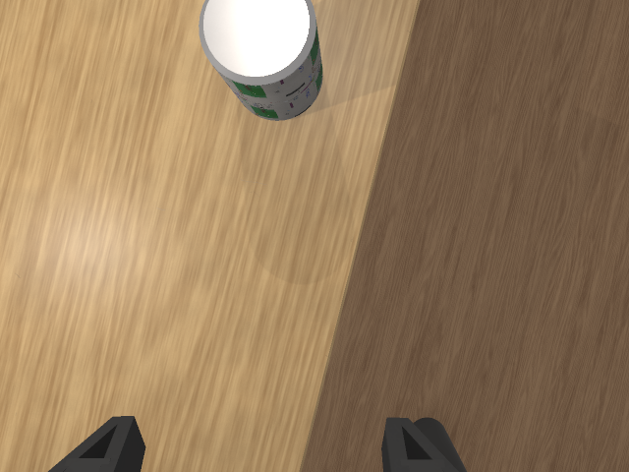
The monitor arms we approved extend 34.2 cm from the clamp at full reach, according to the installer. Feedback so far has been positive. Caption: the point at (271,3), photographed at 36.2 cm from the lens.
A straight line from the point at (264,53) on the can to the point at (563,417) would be 134.2 cm long.
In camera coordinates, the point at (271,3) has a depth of 36.2 cm.
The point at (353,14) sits 48.2 cm from the camera.
